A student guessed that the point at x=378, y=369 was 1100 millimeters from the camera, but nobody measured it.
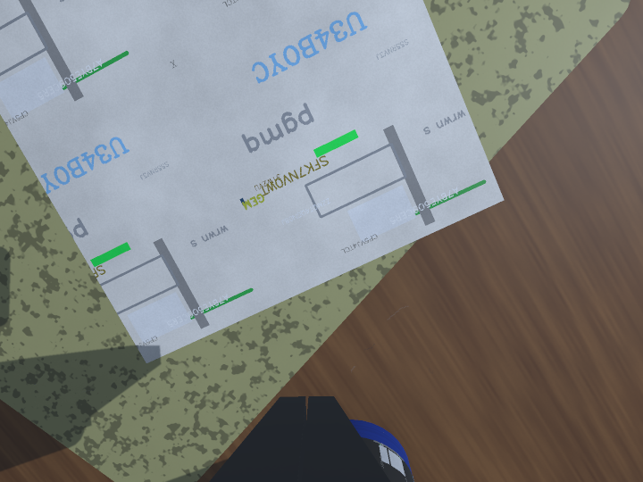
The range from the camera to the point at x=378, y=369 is 224 millimeters.
